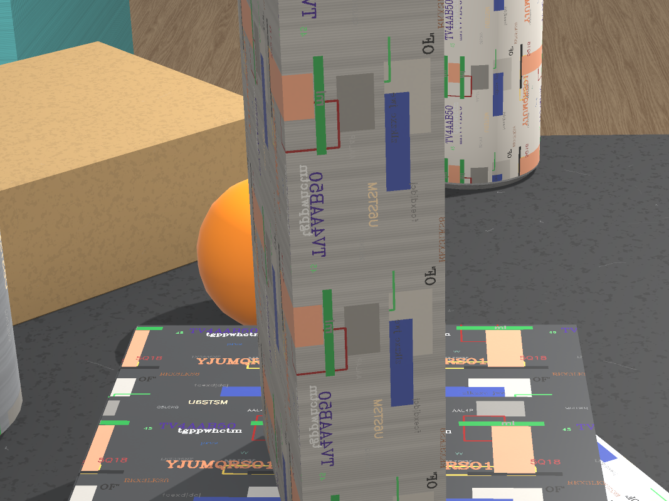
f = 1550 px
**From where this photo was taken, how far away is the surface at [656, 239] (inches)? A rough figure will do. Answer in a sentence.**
The depth of the surface at [656, 239] is 29 inches.

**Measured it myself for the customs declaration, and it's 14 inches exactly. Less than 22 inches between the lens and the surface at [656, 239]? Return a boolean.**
True

